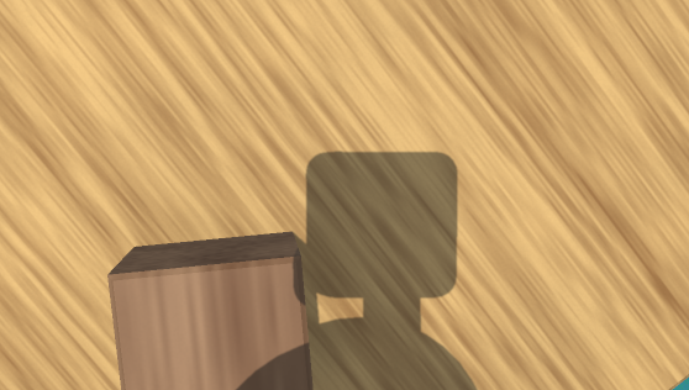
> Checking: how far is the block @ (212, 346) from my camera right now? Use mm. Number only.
198
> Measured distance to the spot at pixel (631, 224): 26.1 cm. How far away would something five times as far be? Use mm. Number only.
1305
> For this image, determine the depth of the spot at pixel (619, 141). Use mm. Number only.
258
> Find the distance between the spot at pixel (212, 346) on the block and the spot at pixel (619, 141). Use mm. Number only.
141
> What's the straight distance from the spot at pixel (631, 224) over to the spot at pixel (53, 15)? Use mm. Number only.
187
